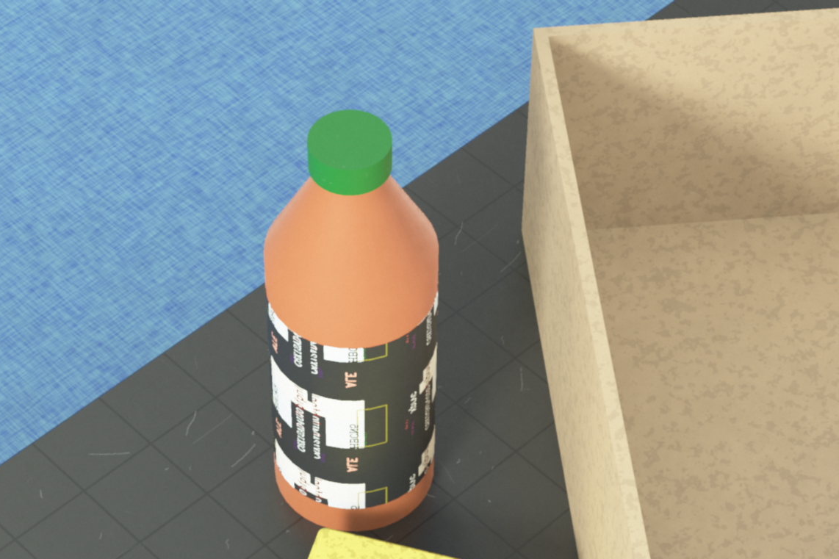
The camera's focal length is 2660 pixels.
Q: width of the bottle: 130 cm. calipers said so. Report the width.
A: That 130 cm doesn't fit this picture. I'd estimate 6.3 cm.
